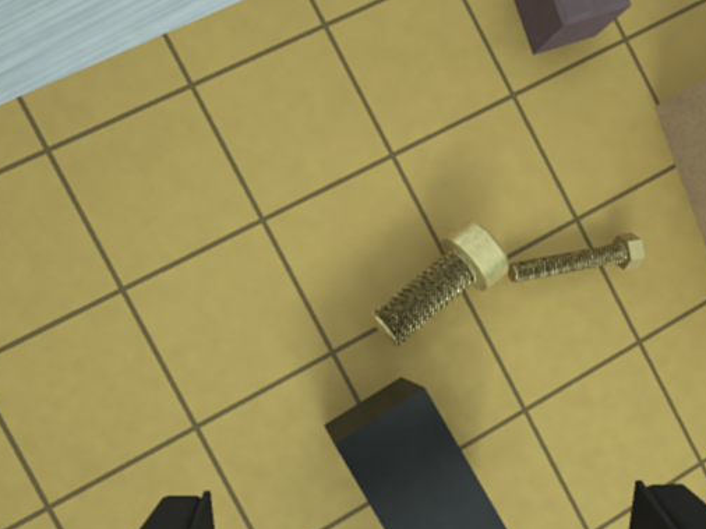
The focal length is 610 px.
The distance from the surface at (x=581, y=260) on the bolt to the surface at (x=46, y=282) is 14.9 centimeters.
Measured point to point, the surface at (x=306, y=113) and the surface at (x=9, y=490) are 12.9 centimeters apart.
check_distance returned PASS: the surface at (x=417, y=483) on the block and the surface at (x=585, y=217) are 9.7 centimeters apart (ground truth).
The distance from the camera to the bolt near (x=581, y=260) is 18 centimeters.
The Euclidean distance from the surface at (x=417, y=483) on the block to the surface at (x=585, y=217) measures 9.7 centimeters.
